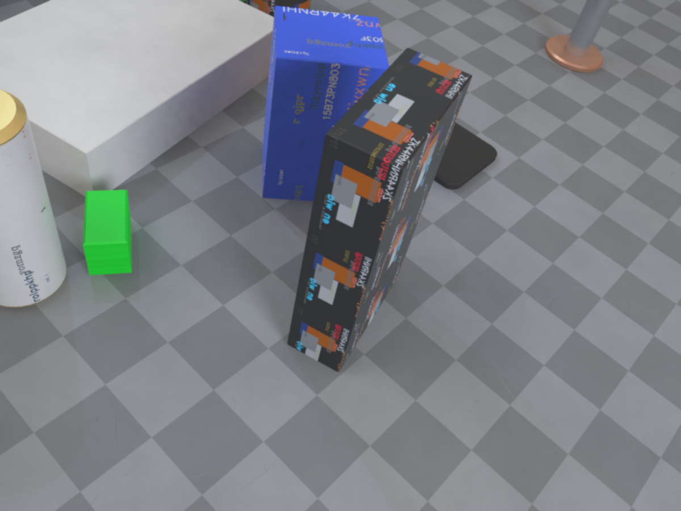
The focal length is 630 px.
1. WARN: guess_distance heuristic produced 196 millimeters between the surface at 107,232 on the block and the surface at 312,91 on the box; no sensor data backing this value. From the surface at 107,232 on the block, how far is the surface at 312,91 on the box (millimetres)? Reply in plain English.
~163 millimeters
